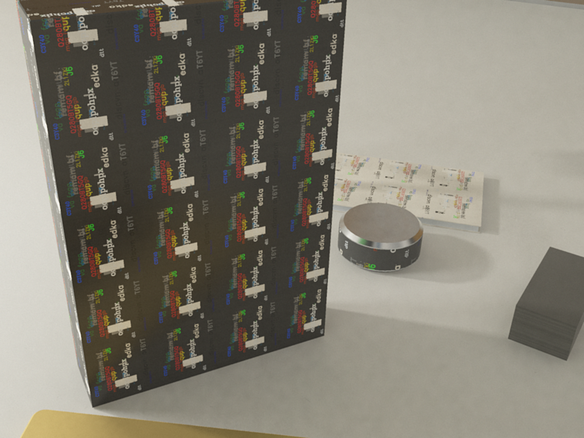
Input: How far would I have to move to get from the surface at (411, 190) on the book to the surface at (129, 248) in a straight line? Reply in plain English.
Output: Roughly 16.9 inches in a straight line.
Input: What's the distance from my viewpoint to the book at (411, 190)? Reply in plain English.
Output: Roughly 33.3 inches from the viewpoint.
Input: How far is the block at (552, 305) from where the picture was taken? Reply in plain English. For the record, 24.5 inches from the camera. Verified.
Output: The depth is 24.5 inches.
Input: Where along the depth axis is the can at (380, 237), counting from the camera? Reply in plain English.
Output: The camera is 28 inches from the can at (380, 237).
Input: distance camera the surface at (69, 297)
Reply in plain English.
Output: 21.1 inches.
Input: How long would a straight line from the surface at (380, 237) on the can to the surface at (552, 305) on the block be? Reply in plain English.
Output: It comes to 6.8 inches.
